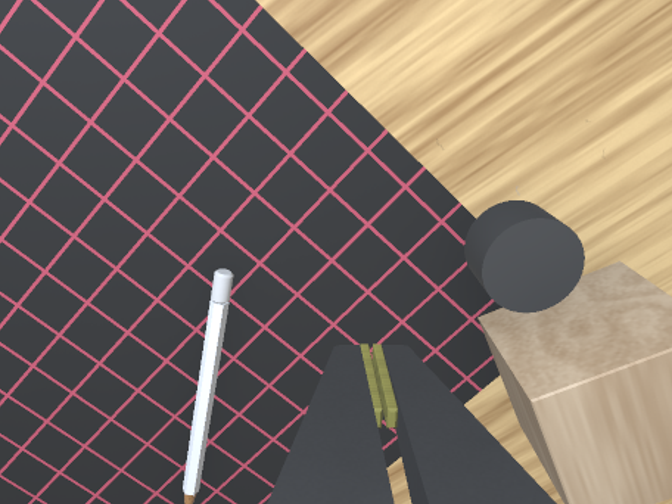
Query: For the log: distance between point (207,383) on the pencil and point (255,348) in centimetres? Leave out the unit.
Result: 2.6
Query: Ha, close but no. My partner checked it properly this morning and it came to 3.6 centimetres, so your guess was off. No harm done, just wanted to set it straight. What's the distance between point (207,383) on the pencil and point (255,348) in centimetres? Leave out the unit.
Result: 3.6
